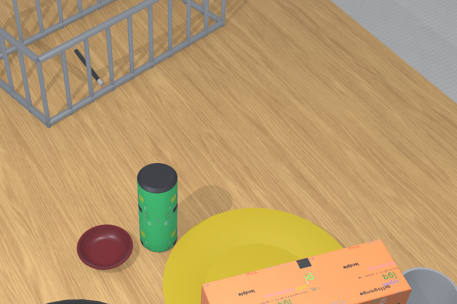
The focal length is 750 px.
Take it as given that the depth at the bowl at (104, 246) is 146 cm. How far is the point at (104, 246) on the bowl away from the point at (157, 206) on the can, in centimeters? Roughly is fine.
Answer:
Straight line: 17 cm.
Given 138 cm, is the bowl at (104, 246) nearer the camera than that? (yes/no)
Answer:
No.
